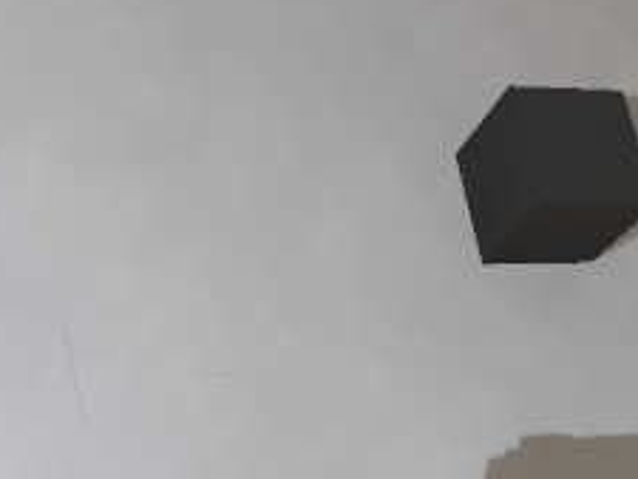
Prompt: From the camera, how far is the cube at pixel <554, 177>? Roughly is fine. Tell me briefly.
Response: 41 cm, roughly.

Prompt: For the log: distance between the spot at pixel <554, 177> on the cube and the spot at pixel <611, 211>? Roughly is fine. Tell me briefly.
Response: Around 3 cm, point to point.

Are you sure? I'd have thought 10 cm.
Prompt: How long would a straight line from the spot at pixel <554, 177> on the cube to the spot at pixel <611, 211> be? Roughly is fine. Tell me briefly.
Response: About 3 cm.

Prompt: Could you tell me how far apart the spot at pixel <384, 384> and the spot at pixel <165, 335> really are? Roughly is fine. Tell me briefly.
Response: About 8 cm apart.

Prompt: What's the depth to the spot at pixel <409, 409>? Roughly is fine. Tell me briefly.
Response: The spot at pixel <409, 409> sits about 40 cm away.

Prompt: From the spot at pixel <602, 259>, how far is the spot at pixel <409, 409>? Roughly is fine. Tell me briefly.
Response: I get 11 cm.

